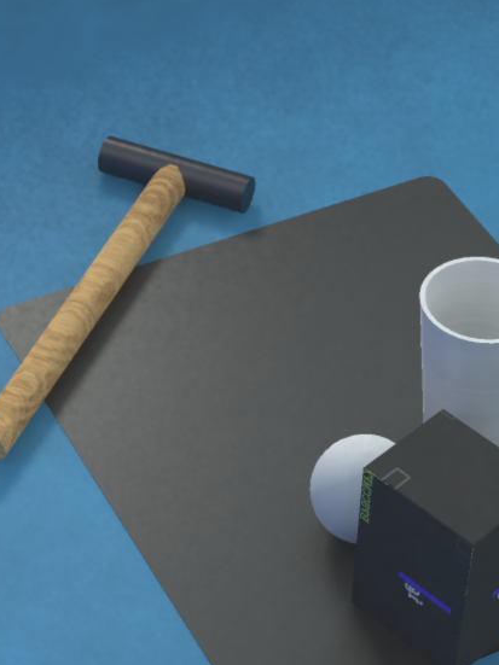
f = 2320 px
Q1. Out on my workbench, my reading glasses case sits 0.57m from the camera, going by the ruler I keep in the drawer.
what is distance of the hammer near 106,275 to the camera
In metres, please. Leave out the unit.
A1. 1.55

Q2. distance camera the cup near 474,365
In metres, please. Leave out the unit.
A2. 1.4

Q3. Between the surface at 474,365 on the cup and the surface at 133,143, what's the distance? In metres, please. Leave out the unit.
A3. 0.37

